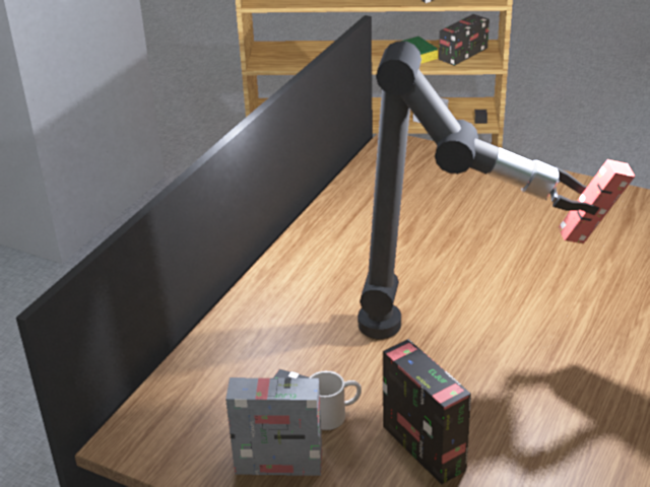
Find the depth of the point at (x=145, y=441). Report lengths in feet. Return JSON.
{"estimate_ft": 6.7}
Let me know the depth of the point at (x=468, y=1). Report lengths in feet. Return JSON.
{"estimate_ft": 10.3}
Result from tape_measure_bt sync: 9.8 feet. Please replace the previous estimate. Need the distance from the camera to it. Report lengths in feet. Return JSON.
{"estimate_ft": 9.8}
